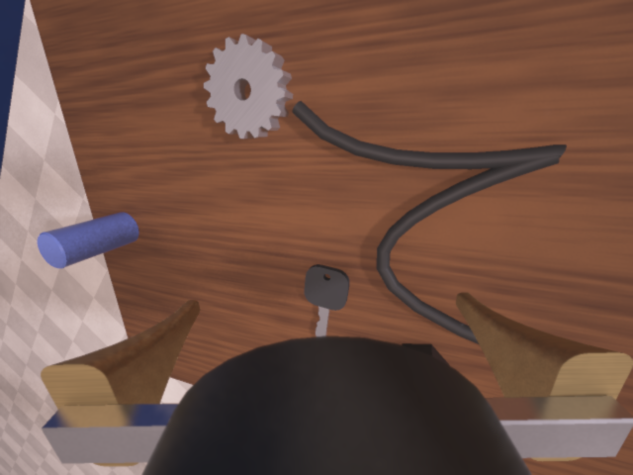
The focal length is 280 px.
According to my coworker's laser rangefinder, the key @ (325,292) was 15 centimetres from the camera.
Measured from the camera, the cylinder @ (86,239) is 15.7 centimetres away.
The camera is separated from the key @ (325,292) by 15 centimetres.
